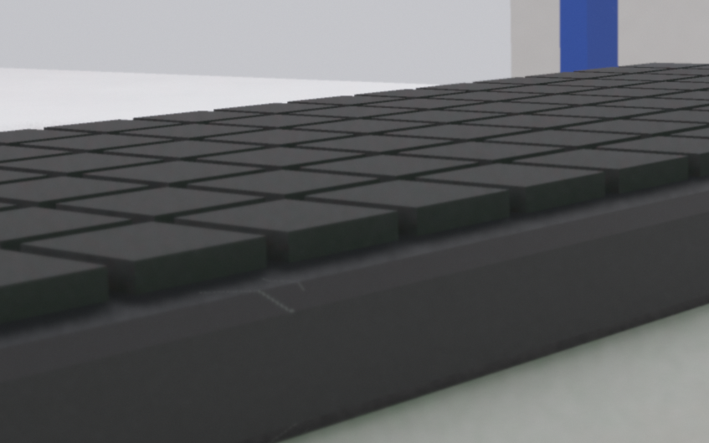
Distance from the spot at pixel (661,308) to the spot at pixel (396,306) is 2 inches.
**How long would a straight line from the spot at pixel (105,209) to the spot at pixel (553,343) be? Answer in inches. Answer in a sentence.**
I get 2.1 inches.

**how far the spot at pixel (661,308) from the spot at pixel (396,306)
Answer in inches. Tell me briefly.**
2 inches

